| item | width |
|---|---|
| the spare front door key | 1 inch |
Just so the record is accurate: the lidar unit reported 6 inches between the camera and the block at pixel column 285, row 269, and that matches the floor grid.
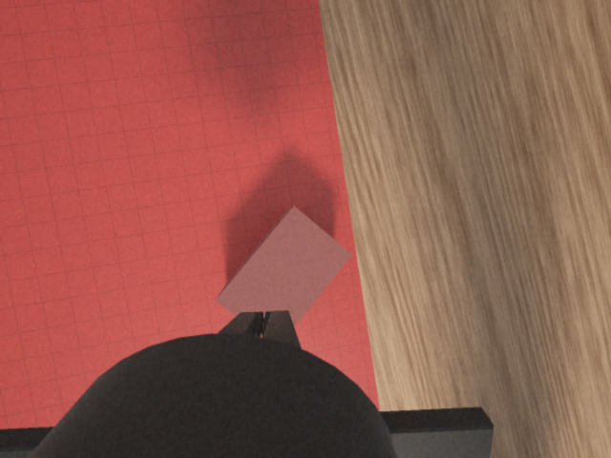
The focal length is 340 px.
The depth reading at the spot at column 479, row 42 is 8 inches.
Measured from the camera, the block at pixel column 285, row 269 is 6 inches away.
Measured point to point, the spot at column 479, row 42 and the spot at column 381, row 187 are 4 inches apart.
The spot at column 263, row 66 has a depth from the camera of 7 inches.
